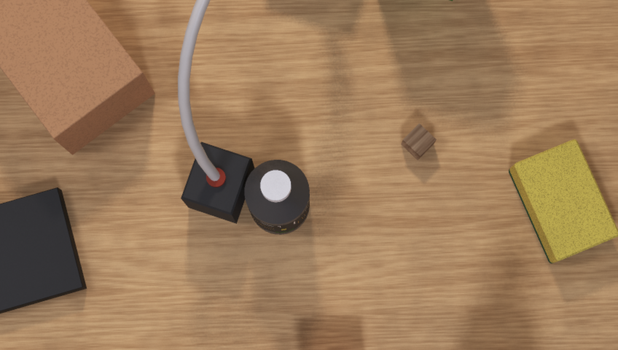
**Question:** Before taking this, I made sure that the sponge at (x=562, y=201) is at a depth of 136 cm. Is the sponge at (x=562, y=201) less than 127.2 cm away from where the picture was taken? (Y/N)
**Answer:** N

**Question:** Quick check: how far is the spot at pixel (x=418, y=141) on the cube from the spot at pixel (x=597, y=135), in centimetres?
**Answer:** 24.2 cm

